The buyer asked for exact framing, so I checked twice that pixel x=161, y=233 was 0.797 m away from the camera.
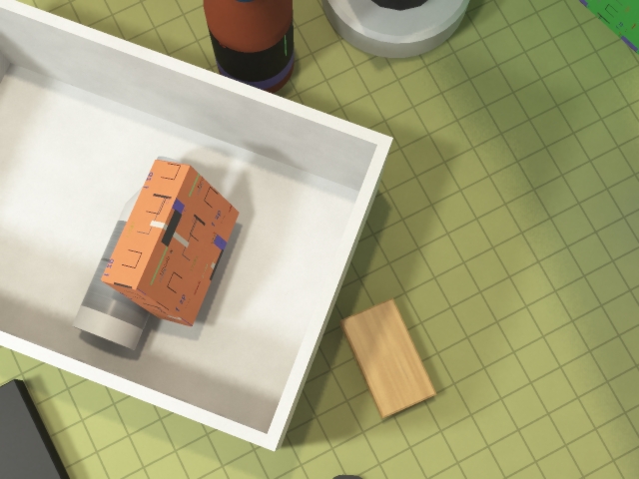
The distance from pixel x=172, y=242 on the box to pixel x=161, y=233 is 0.019 m.
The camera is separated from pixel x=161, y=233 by 0.797 m.
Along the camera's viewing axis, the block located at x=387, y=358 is 0.88 m out.
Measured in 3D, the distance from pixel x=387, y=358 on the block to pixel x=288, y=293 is 0.119 m.
